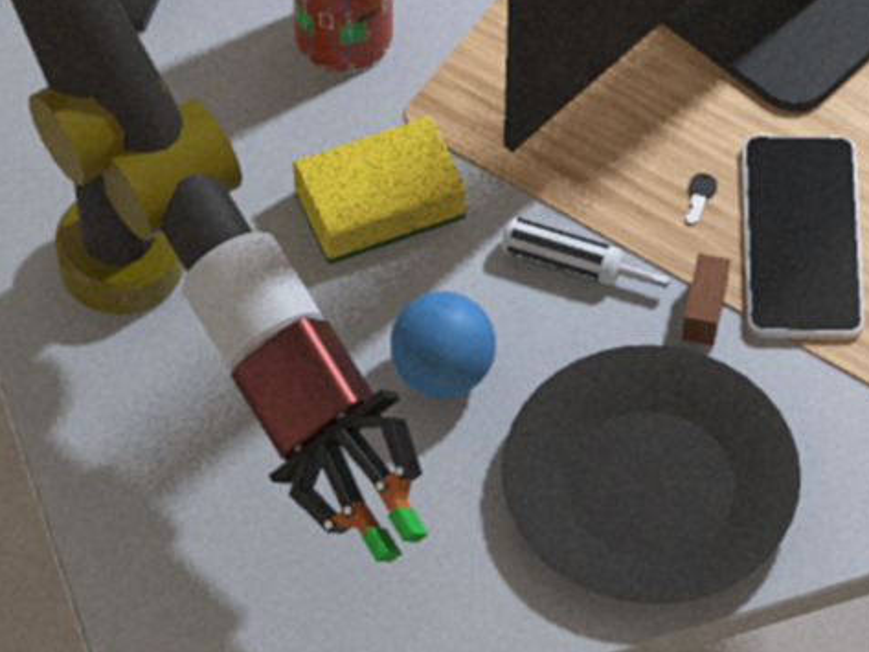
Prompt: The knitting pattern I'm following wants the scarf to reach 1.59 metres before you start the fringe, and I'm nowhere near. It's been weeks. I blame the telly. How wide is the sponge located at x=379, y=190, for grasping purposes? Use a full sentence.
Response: The sponge located at x=379, y=190 has a width of 0.07 metres.

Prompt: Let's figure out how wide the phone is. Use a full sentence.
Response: Edge to edge, the phone spans 0.07 metres.

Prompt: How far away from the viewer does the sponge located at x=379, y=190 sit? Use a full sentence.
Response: The distance between the lens and the sponge located at x=379, y=190 is 2.37 metres.

